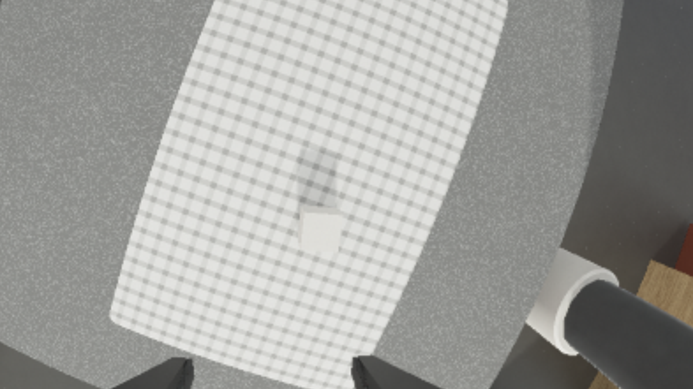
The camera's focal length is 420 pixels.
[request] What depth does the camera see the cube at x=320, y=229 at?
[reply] 11.2 inches
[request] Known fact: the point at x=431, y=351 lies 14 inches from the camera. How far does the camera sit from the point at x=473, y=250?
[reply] 13.6 inches
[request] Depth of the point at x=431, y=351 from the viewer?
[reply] 14 inches
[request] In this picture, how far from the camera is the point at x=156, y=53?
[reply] 10.8 inches
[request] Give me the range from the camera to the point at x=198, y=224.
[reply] 11.8 inches
